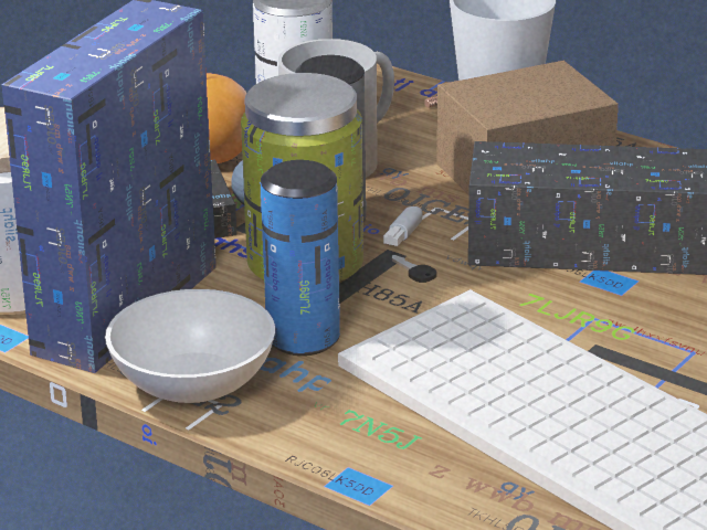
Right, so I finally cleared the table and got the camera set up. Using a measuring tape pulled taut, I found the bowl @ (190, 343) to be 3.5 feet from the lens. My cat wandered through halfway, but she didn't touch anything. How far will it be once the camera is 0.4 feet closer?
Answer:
Going by the figure you gave, it's 3.1 feet.
